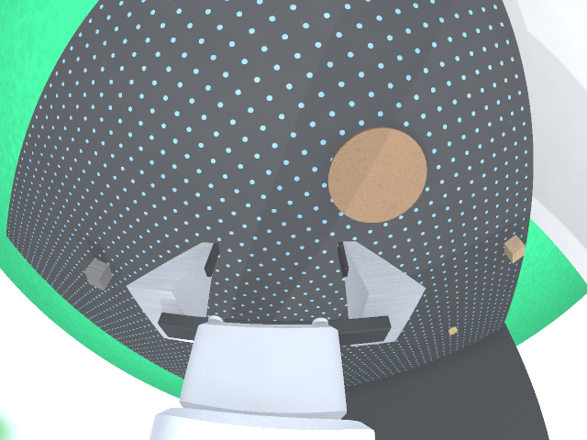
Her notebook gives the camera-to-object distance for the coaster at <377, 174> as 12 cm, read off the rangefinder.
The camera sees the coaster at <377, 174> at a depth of 12 cm.
